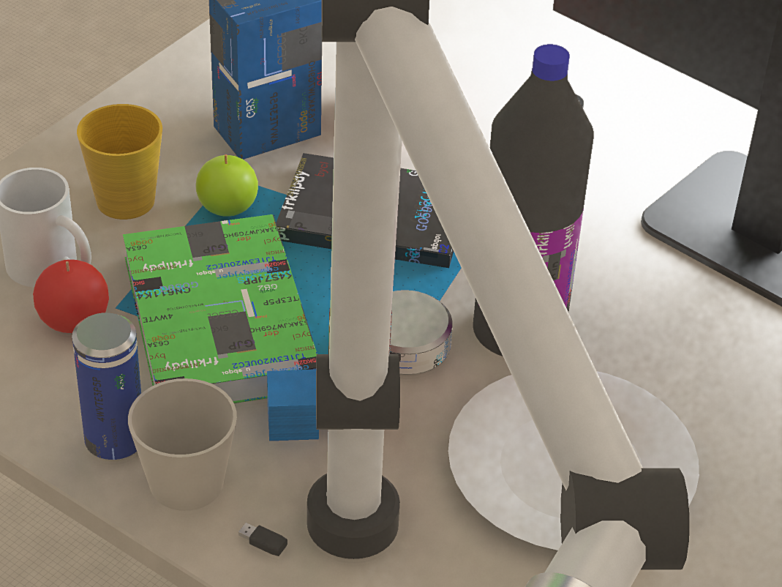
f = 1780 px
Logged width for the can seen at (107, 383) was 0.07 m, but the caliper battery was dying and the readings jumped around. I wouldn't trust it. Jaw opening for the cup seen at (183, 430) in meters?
0.09 m
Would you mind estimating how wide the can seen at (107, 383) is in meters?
0.05 m
